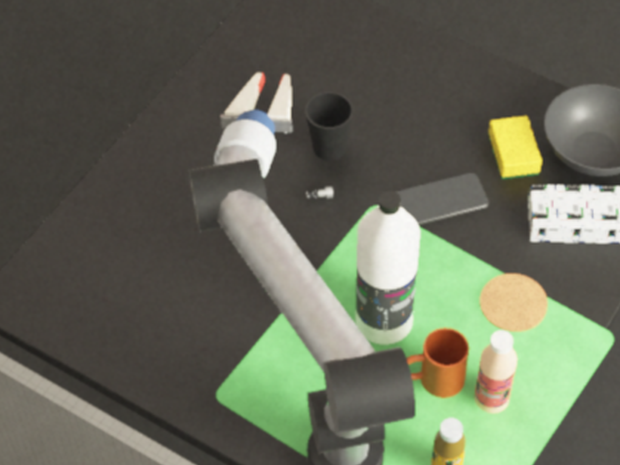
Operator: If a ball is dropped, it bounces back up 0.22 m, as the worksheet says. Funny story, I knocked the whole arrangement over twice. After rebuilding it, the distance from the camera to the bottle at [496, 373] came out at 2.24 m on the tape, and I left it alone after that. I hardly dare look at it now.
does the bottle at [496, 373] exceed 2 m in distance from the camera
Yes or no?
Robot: yes
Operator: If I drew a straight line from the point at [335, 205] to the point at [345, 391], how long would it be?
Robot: I get 0.82 m.
